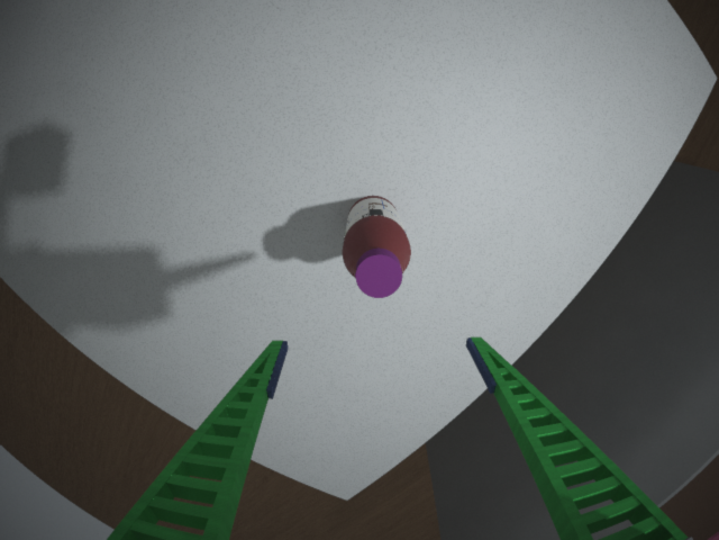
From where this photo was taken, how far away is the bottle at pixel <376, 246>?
The camera is 238 mm from the bottle at pixel <376, 246>.

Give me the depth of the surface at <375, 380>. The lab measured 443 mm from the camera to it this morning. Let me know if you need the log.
Using the given value, 443 mm.

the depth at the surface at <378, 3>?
That's 281 mm.

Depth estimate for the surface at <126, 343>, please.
433 mm.

